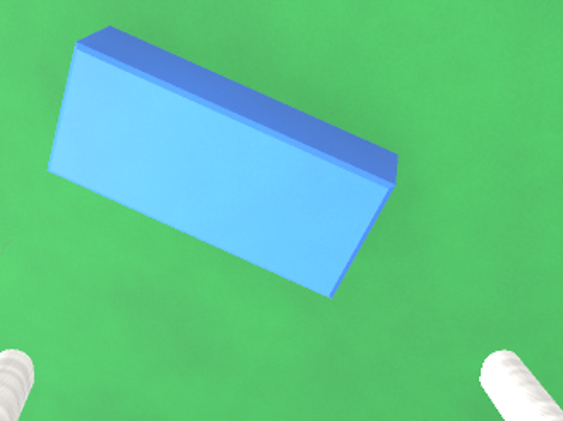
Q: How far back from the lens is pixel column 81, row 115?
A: 17.9 centimetres.
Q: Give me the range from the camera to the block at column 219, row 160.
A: 17.7 centimetres.
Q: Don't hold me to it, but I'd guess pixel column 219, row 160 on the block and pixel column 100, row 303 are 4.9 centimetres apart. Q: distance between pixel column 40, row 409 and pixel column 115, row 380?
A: 4.1 centimetres.
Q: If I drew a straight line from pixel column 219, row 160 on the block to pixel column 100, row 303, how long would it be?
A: 8.8 centimetres.
